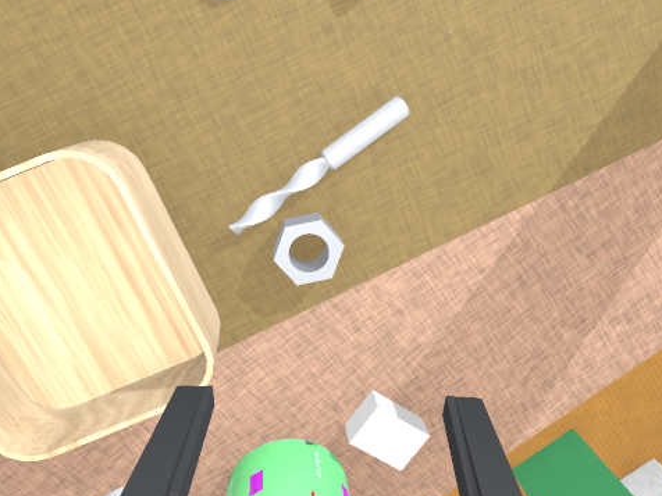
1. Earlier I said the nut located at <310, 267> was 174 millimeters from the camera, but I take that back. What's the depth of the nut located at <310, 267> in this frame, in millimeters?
281
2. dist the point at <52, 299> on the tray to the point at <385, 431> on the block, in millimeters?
196
